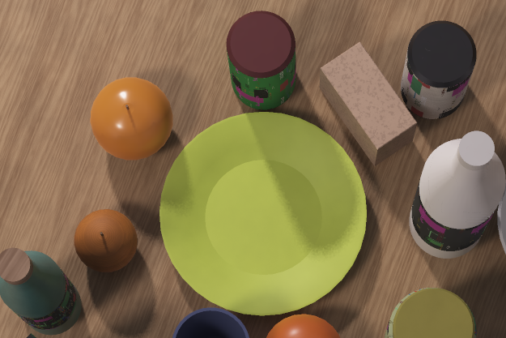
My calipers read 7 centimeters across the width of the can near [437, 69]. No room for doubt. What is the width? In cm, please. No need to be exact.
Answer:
7 centimeters
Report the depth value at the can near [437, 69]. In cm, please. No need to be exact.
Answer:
178 centimeters
